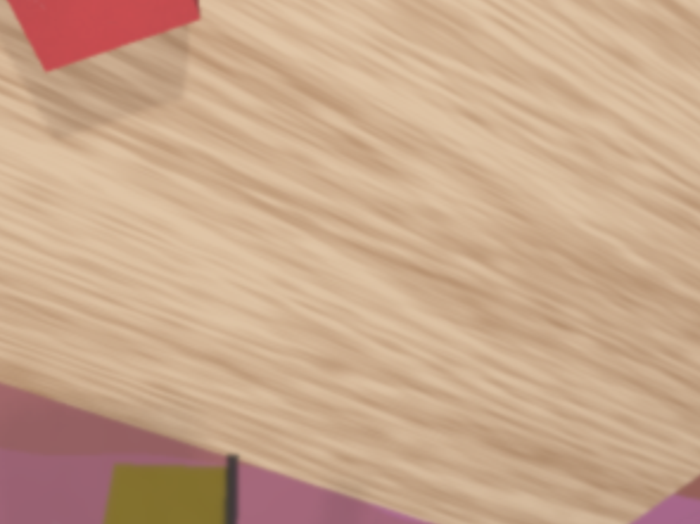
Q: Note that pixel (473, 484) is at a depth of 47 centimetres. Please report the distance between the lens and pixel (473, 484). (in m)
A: 0.47 m
